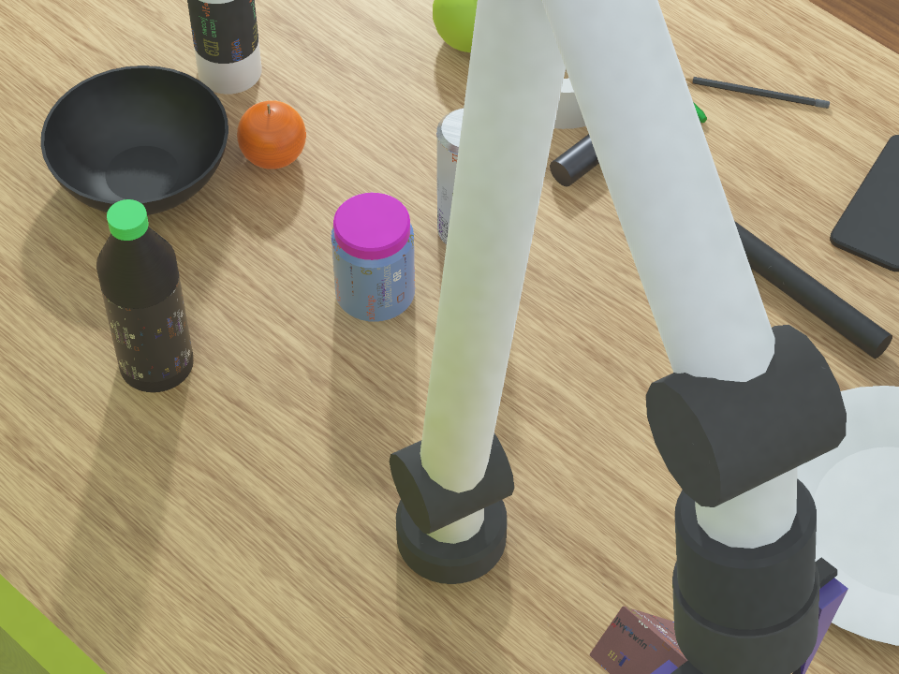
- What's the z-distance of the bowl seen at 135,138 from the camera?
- 1.82 m
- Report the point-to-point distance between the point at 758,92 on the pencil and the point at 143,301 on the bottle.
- 0.63 m
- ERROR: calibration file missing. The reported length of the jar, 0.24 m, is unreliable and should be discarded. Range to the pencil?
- 1.85 m
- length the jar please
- 0.11 m
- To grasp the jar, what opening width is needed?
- 0.07 m
